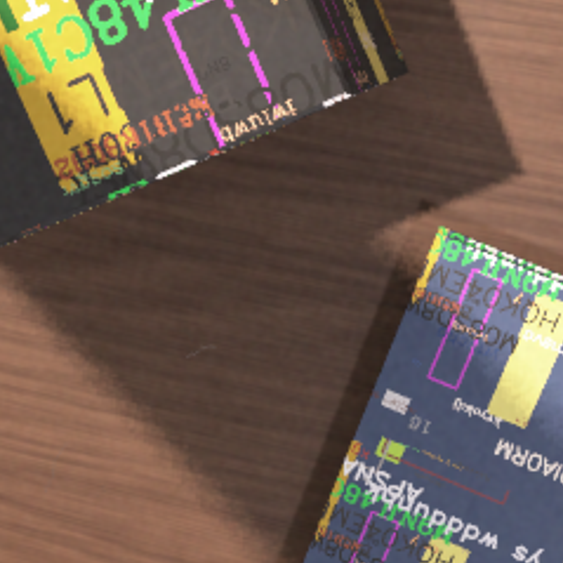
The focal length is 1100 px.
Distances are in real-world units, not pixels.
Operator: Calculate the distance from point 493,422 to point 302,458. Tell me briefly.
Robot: Straight line: 5.3 cm.
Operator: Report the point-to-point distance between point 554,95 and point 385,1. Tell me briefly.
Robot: Straight line: 4.6 cm.
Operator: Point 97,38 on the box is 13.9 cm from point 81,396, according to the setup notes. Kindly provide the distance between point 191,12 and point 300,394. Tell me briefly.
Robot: I get 13.2 cm.
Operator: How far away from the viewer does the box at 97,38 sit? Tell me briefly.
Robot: It's 18.1 cm away.
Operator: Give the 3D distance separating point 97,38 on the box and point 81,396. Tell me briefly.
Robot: It's 13.9 cm, as stated.
